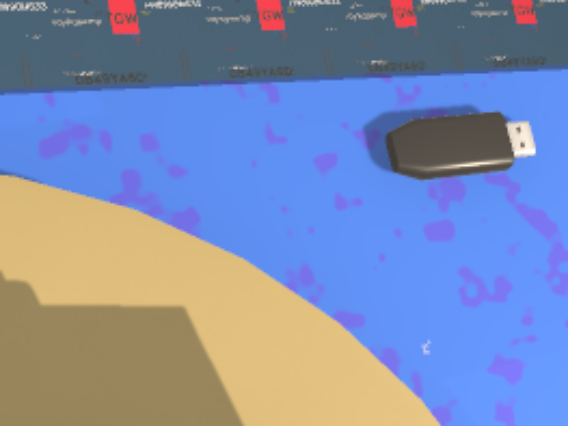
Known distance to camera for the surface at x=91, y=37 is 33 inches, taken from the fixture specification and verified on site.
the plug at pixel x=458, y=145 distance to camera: 6.7 inches
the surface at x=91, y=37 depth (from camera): 33 inches
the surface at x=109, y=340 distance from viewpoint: 5.5 inches
